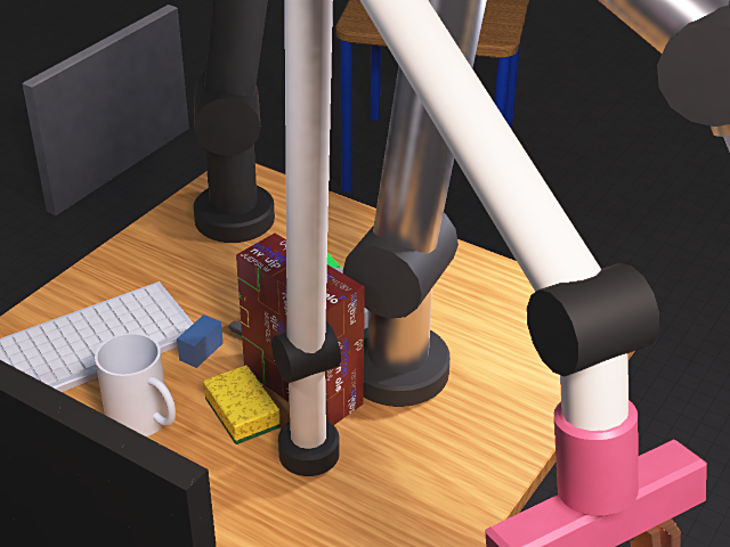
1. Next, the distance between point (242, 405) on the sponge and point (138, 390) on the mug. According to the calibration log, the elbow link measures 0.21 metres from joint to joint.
Close to 0.129 metres.
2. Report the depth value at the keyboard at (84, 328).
It's 1.571 metres away.
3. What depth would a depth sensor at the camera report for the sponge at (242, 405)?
About 1.434 metres from the camera.
